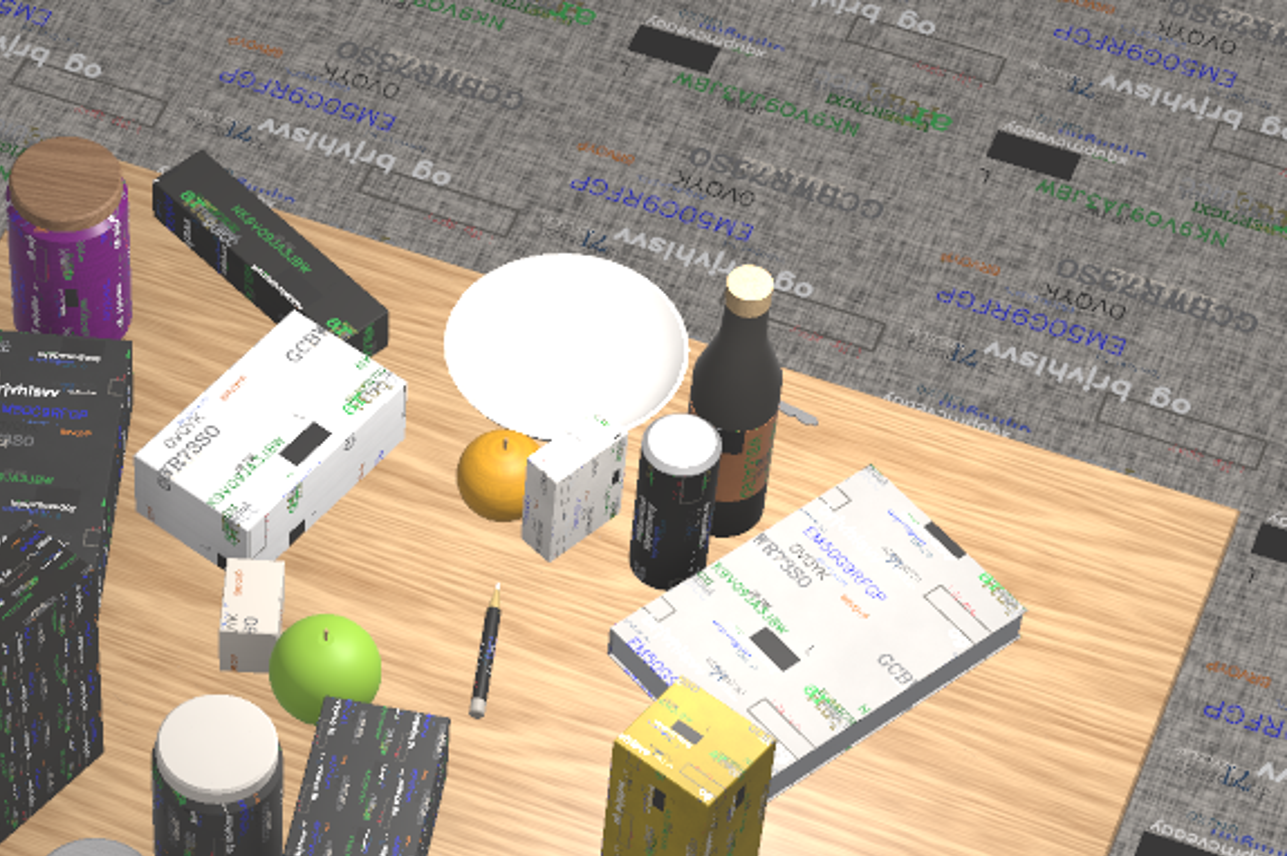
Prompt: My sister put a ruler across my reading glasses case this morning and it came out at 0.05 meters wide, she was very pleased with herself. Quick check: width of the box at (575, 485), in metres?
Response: 0.08 meters

